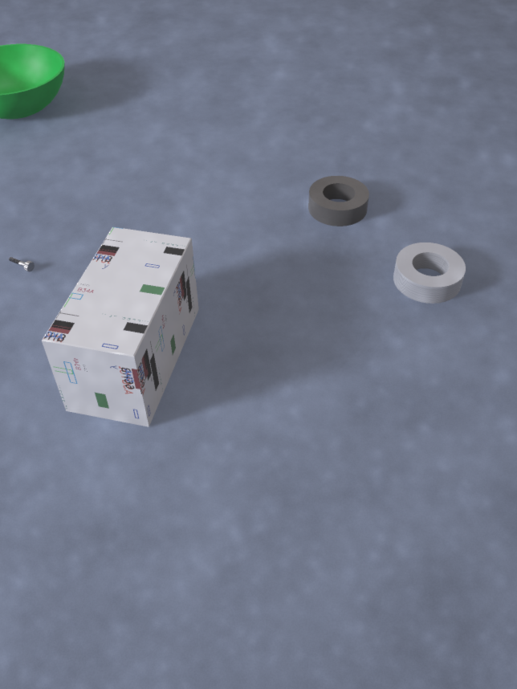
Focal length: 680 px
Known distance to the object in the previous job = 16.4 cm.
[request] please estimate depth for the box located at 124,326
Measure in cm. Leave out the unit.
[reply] 46.1
